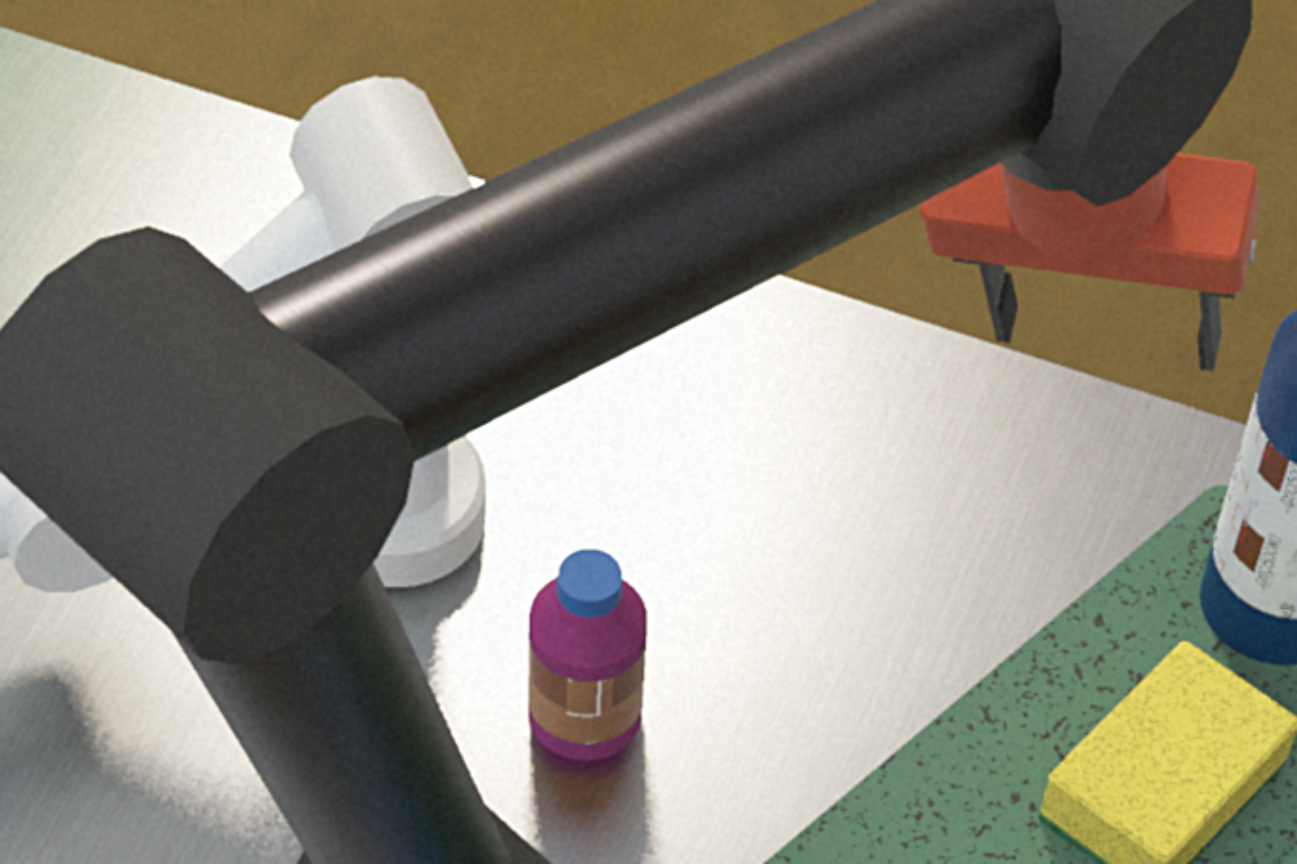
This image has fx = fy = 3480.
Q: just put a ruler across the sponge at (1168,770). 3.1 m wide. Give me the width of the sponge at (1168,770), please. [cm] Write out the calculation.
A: 3.1 m can't be right, so I'll go by the picture.
Depth ≈ 161.5 cm
Edge pixels: (1112, 715), (1227, 825)
Span in pixels = √((1227 − 1112)² + (825 − 715)²) = 159 px
True span = depth × span in pixels / focal length = 161.5 × 159 / 3480 = 7.4 cm
